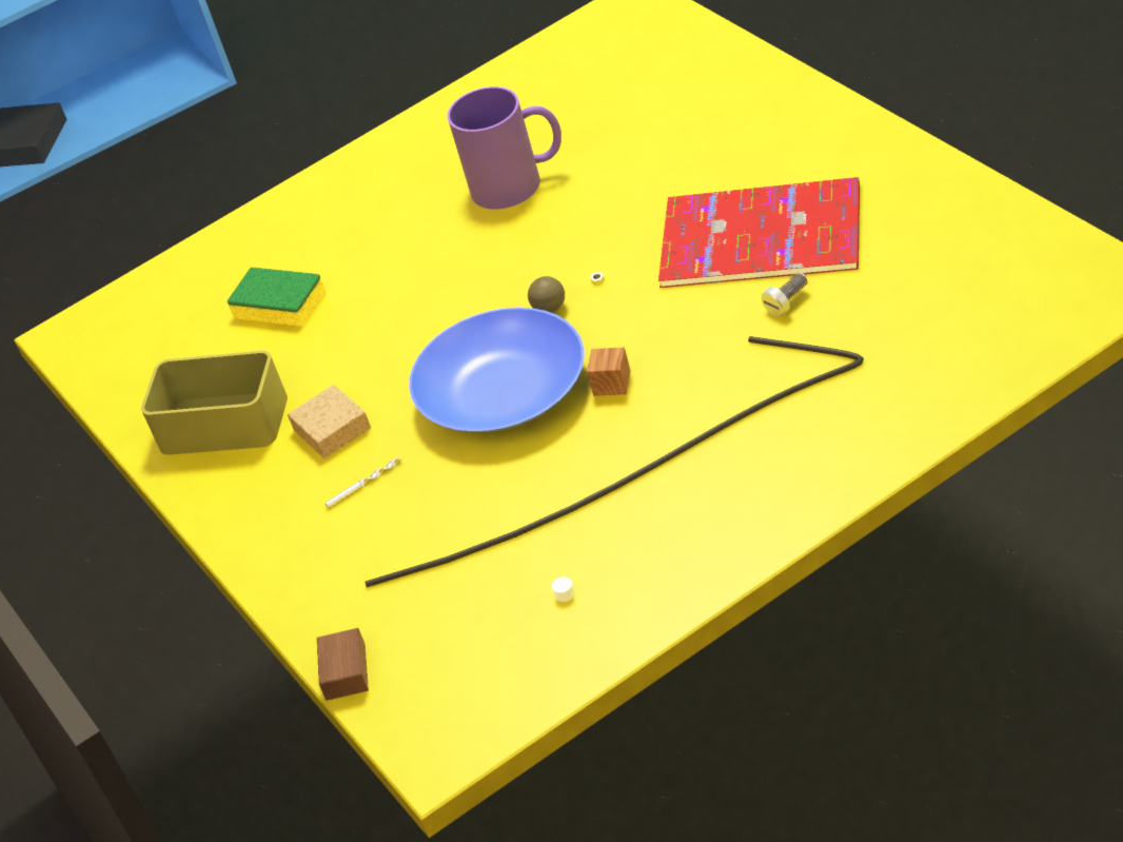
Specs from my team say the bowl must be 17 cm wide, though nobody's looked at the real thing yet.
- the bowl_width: 18 cm
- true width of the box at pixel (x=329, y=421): 7 cm
